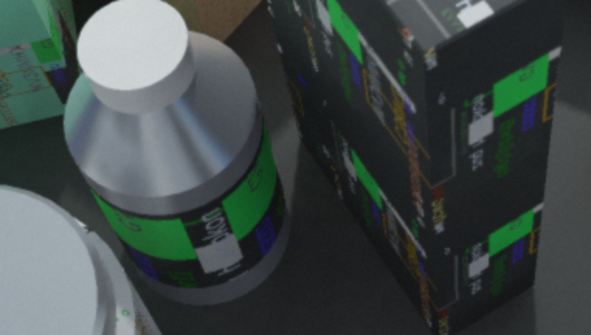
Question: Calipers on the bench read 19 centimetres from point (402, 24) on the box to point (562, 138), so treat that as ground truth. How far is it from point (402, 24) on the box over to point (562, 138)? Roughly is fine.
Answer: 19 centimetres

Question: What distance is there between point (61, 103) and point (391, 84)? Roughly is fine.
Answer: 19 centimetres

